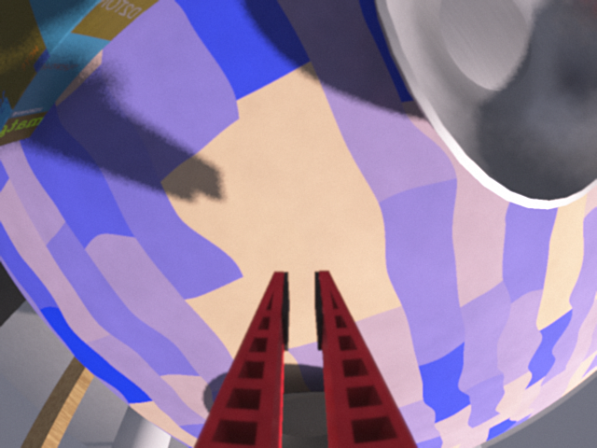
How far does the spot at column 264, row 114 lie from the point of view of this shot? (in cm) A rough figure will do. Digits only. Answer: 12
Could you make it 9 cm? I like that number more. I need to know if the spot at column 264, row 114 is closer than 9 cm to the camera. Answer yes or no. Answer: No
